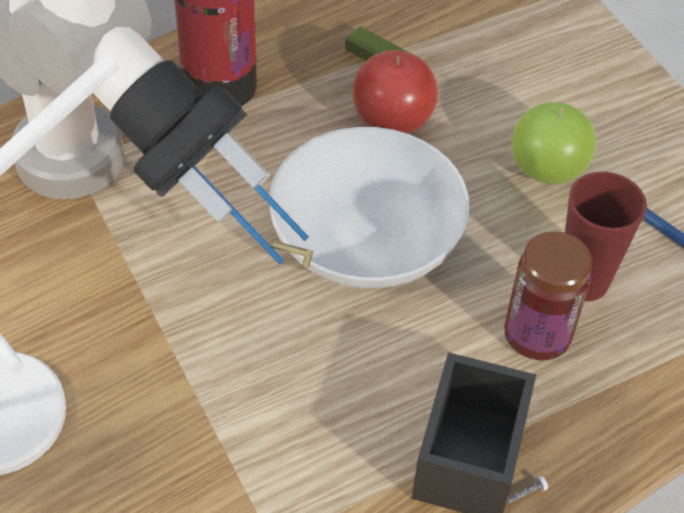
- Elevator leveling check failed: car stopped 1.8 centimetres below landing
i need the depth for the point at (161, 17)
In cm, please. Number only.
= 152
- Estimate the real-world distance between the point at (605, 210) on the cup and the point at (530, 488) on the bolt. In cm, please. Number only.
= 26.1
